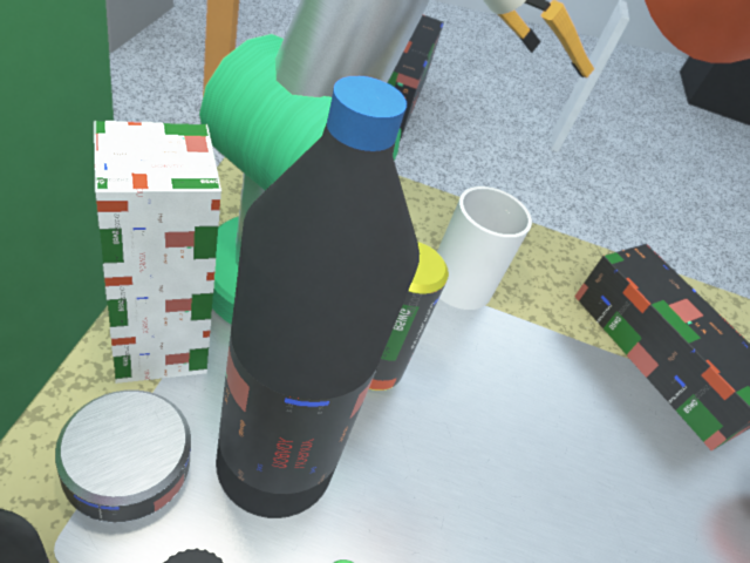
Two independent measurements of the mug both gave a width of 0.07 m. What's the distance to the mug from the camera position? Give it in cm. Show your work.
Physical size ≈ 7.0 cm (your figure)
Endpoints: (445, 232), (509, 264)
Apparent size = √((509 − 445)² + (264 − 232)²) = 72 px
Focal length ≈ 620 px
Depth = focal length × physical size / apparent size = 620 × 7.0 / 72 = 60.3 cm
